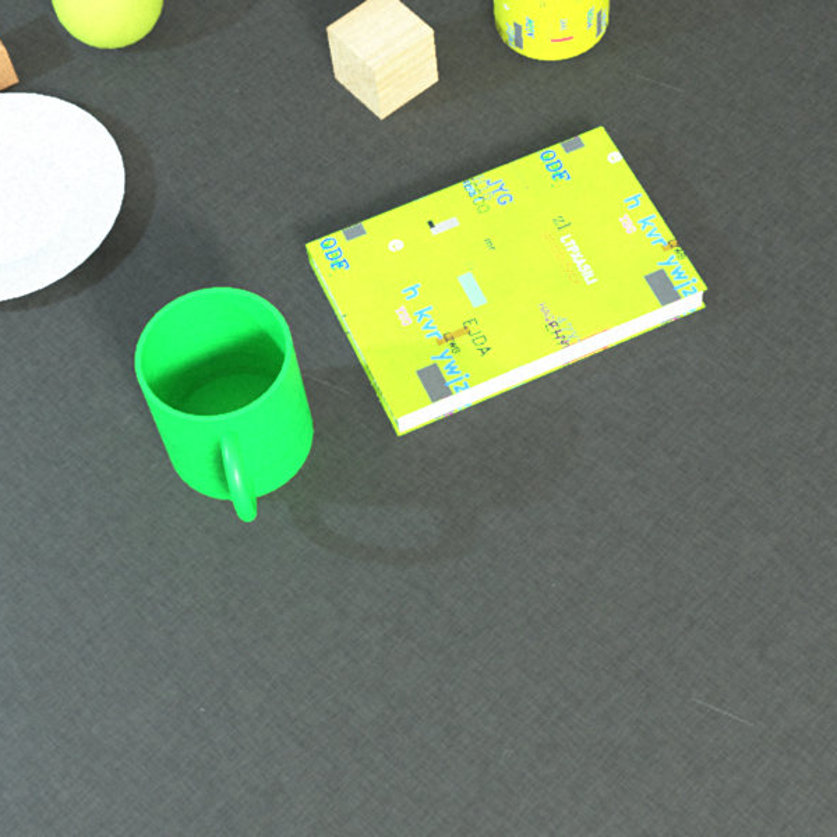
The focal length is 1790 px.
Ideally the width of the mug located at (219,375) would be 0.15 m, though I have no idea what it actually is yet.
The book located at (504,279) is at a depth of 1.098 m.
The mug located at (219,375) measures 0.085 m across.
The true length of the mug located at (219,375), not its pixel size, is 0.124 m.
